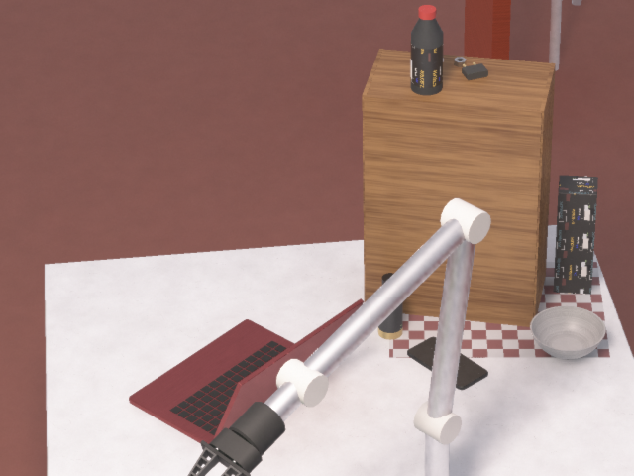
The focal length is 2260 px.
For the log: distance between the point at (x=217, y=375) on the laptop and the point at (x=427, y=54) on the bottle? Straight-line distance, the point at (x=217, y=375) on the laptop to the point at (x=427, y=54) on the bottle: 0.68 meters.
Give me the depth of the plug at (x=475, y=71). Relative to the camera, the plug at (x=475, y=71) sits at a depth of 3.96 meters.
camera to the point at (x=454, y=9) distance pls The camera sees the point at (x=454, y=9) at a depth of 6.43 meters.
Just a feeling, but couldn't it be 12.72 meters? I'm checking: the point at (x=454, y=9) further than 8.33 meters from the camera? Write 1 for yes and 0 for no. 0
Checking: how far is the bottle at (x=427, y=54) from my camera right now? The camera is separated from the bottle at (x=427, y=54) by 3.87 meters.
